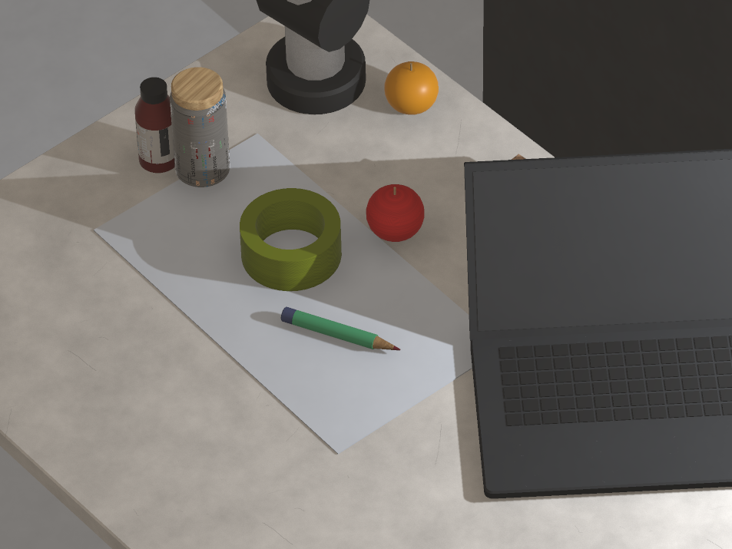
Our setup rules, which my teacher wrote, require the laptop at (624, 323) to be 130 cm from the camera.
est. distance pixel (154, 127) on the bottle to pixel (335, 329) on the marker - 33 cm
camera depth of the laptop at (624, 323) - 422 cm
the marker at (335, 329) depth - 423 cm
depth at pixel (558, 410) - 415 cm
